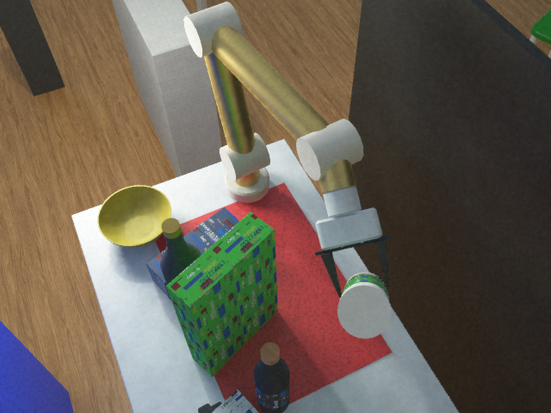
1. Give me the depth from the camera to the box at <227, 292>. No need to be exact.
94 centimetres
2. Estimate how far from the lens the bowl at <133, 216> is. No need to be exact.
132 centimetres
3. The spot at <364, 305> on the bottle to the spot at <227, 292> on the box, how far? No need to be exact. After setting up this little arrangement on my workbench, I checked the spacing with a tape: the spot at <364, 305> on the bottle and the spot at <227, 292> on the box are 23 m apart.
23 m can't be right. It looks like about 23 centimetres.
